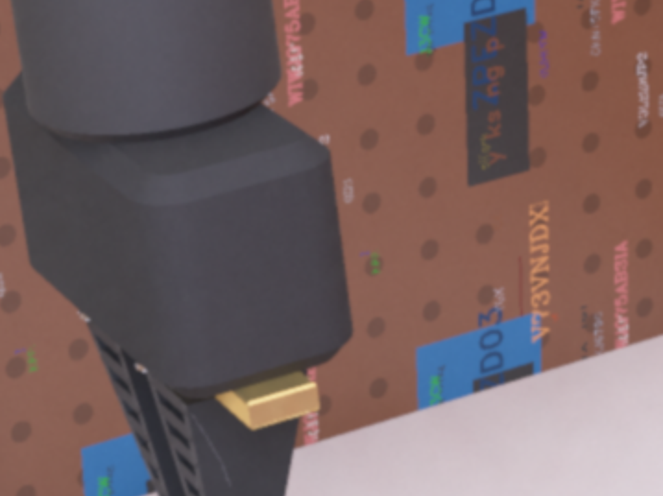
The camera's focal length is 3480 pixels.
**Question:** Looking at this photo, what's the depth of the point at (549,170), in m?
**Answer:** 1.49 metres

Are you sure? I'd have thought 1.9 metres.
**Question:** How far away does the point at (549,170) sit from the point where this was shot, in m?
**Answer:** 1.49 metres

